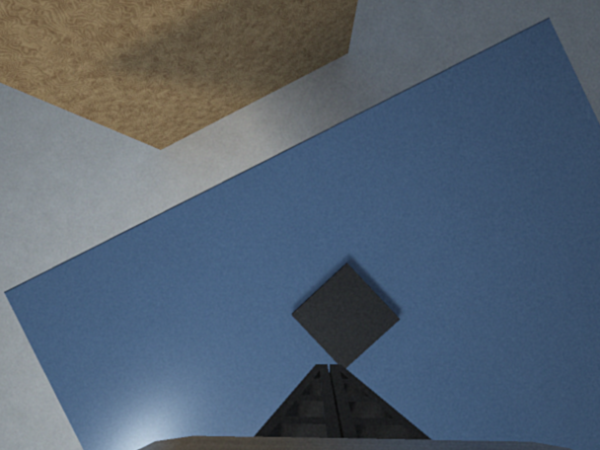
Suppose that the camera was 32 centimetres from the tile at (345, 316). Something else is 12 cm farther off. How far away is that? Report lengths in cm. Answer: 44 cm.
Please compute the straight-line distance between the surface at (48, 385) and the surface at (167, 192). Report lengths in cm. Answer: 67.6 cm.
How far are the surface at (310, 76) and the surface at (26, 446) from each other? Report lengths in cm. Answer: 137.3 cm.
